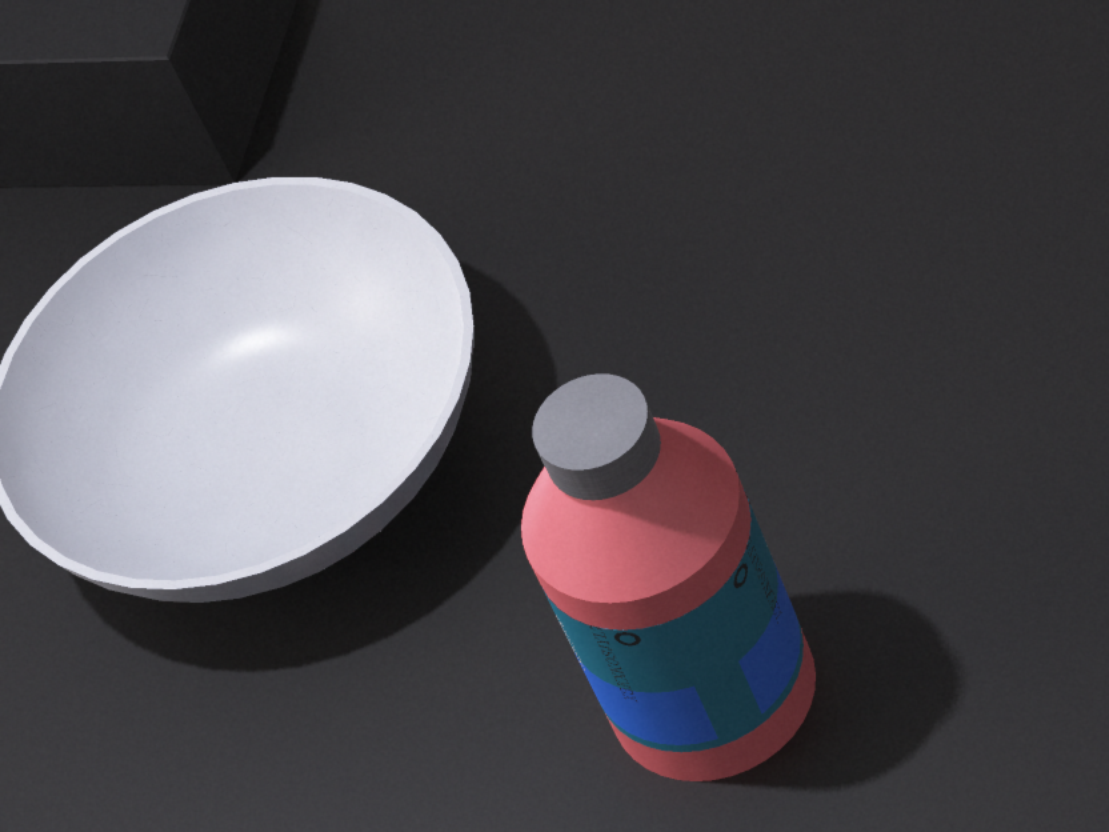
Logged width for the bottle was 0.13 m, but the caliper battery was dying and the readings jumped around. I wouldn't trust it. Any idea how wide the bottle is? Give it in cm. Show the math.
Depth ≈ 100.5 cm
Edge pixels: (560, 622), (758, 528)
Size in the image = √((758 − 560)² + (622 − 528)²) = 219 px
Focal length ≈ 3880 px
True size = depth × size in the image ÷ focal length = 100.5 × 219 ÷ 3880 = 5.7 cm
